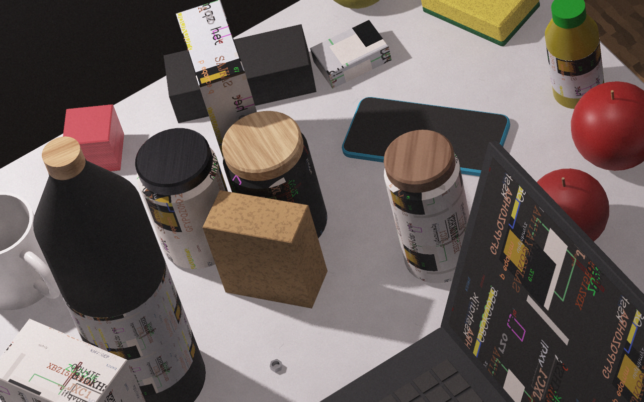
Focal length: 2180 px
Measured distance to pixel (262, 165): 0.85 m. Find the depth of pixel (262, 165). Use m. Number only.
0.85

